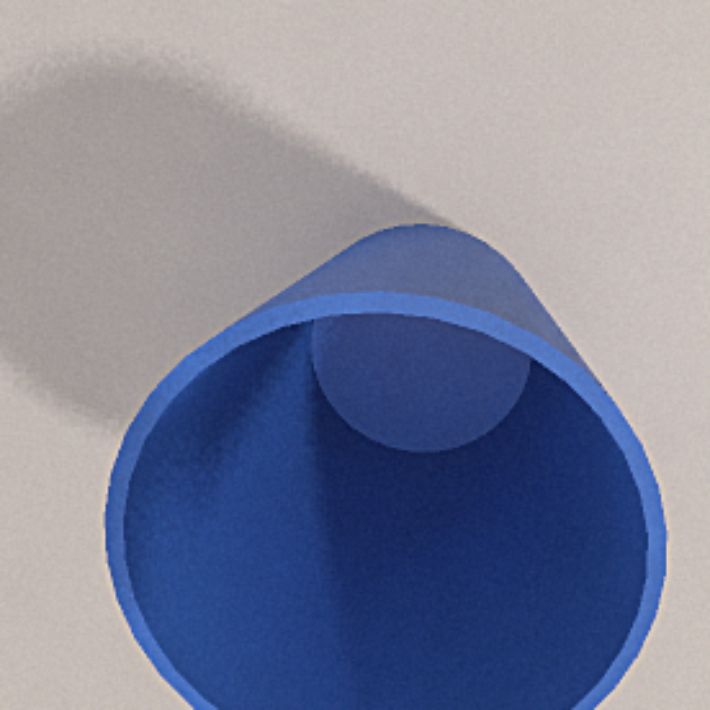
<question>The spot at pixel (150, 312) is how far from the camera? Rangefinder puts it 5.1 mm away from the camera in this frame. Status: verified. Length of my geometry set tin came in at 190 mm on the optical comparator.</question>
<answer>That 5.1 mm doesn't fit this picture. I'd estimate 272 mm.</answer>
